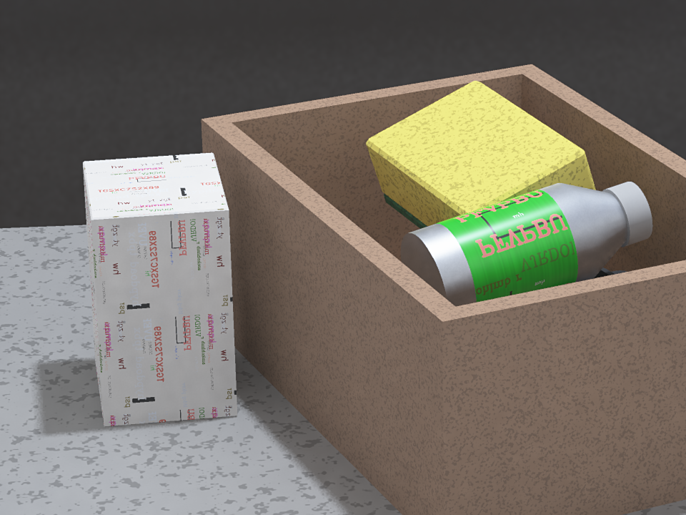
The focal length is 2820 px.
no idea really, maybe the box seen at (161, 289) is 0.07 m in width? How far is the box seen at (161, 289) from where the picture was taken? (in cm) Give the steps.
Physical span: about 7.1 cm
Edges: (90, 294), (232, 285)
Apparent span = sqrt((232 - 90)^2 + (294 - 285)^2) = 142 px
Distance from the camera = focal length * physical span / apparent span = 2820 * 7.1 / 142 = 141.0 cm
